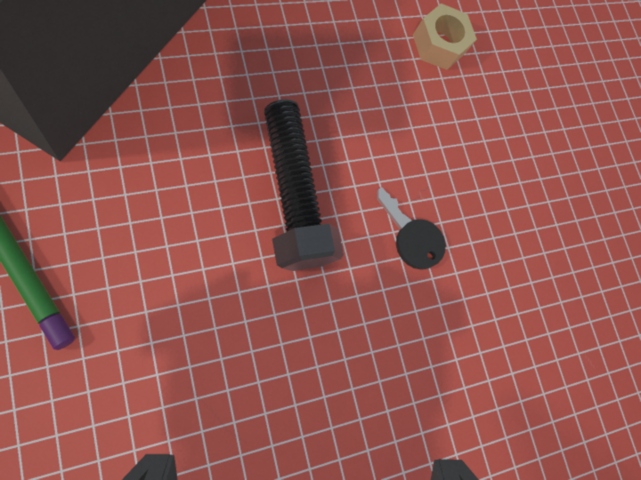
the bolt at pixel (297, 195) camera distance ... 209 mm
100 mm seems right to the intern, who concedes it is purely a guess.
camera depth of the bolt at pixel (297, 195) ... 209 mm
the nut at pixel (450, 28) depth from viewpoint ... 266 mm
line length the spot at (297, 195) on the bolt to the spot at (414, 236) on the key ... 60 mm
